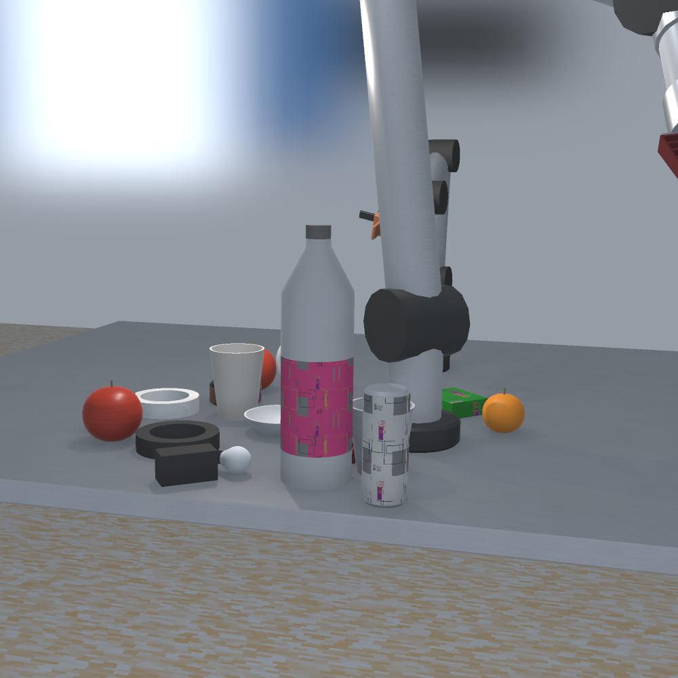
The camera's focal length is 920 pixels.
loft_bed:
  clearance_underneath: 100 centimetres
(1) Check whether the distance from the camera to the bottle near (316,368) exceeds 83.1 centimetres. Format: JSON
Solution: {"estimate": true}
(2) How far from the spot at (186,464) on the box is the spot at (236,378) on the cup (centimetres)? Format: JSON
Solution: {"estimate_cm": 29}
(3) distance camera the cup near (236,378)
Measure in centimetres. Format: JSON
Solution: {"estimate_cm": 137.7}
